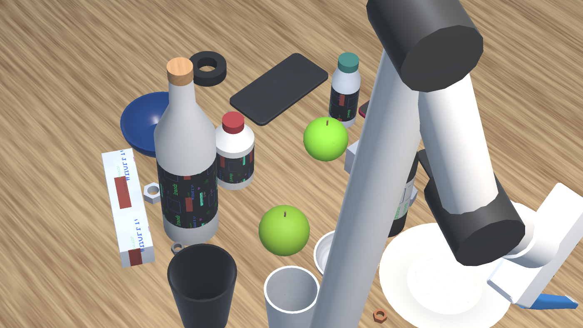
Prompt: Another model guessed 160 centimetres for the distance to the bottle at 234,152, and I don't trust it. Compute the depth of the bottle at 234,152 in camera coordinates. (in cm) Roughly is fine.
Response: 128 centimetres

